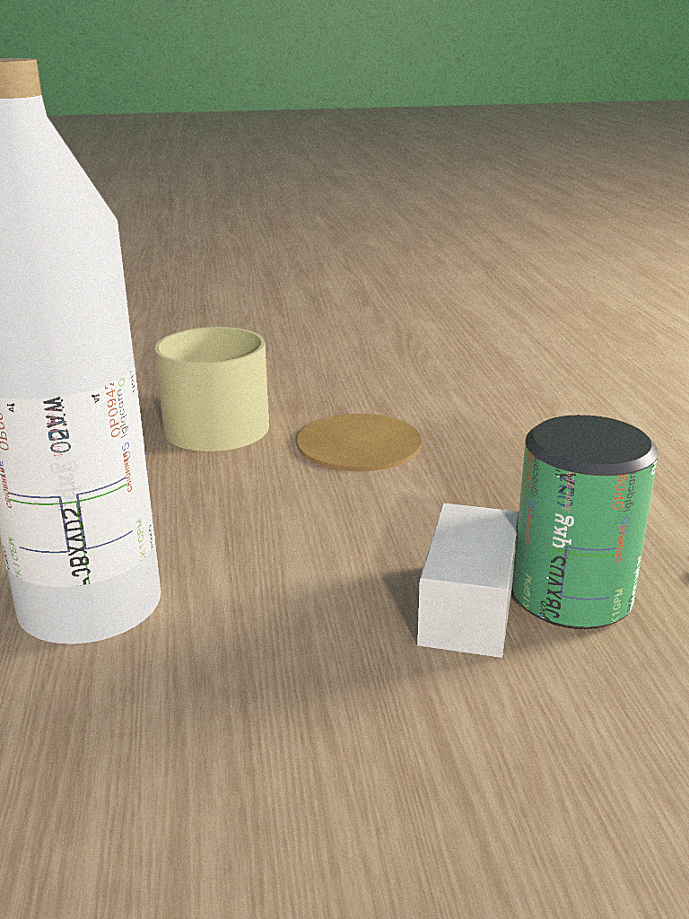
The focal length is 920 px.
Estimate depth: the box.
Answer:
0.509 m
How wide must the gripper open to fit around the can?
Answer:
0.072 m
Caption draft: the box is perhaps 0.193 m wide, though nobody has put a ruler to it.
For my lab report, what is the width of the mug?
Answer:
0.088 m
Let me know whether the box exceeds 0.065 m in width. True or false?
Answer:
False
